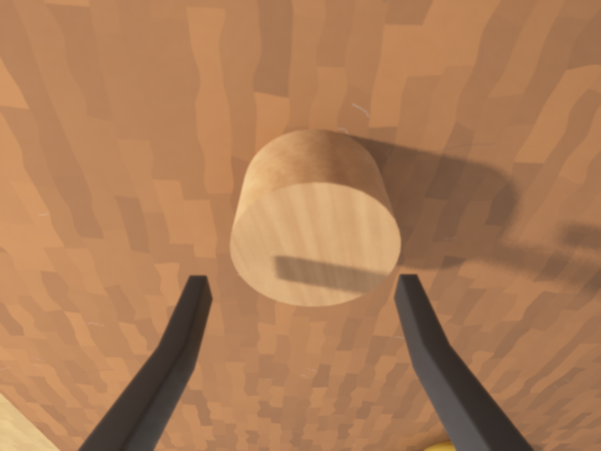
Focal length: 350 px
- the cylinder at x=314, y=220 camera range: 11.7 cm.
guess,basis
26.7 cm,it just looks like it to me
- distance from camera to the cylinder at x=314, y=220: 11.7 cm.
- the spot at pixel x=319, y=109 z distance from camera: 13.3 cm.
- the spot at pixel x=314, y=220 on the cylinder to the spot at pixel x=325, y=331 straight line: 13.2 cm.
